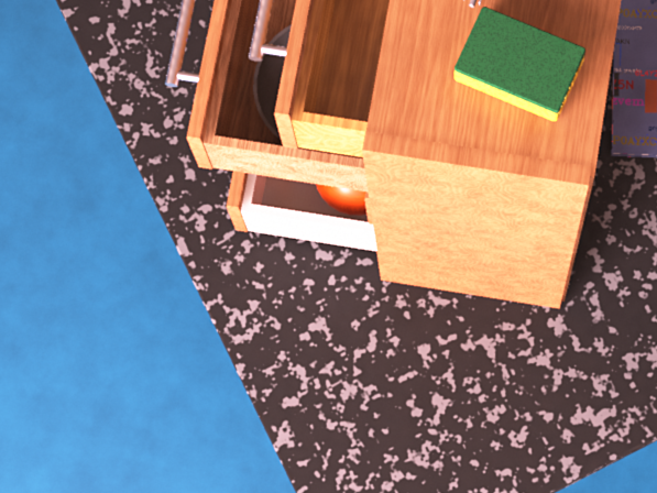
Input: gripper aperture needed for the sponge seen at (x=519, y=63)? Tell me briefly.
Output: Looks like 0.06 m.
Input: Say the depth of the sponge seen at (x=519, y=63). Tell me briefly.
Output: It's 1.65 m away.
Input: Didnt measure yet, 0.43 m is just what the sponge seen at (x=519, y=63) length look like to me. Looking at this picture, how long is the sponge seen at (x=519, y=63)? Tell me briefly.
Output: I make the sponge seen at (x=519, y=63) about 0.09 m.
